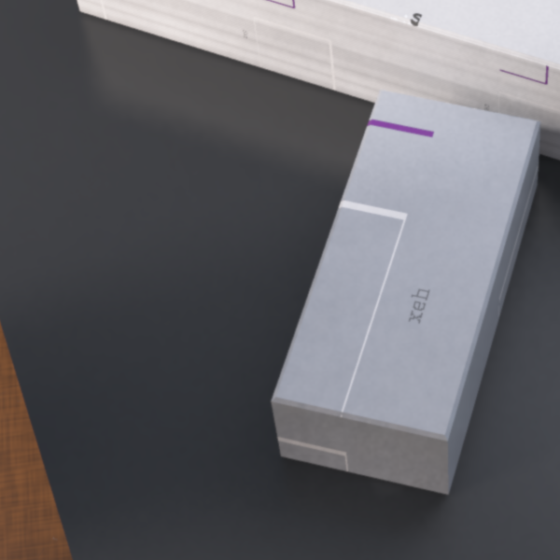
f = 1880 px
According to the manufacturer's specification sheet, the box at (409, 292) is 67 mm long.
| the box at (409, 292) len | 67 mm |
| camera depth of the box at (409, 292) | 308 mm |
